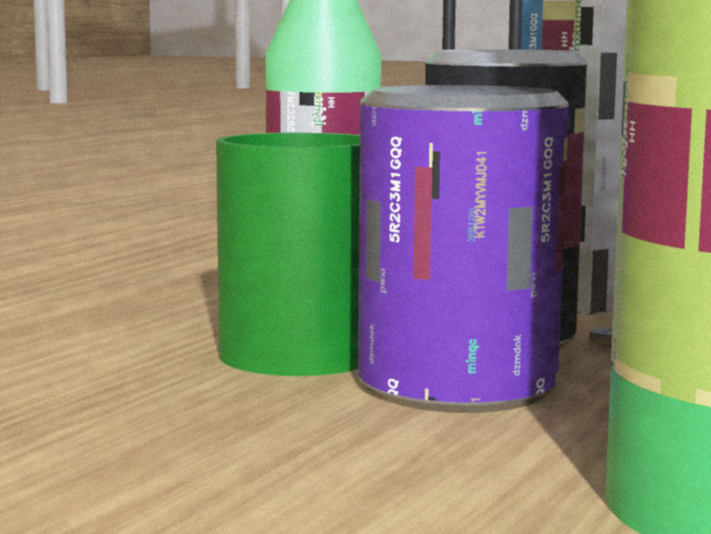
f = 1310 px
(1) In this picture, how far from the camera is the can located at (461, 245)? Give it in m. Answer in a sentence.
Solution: I'd estimate 0.441 metres.
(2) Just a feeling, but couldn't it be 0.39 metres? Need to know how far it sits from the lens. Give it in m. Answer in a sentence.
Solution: The camera is 0.441 metres from the can located at (461, 245).
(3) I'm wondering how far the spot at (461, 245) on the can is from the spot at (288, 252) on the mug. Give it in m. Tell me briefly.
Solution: Estimated: 0.08 metres.
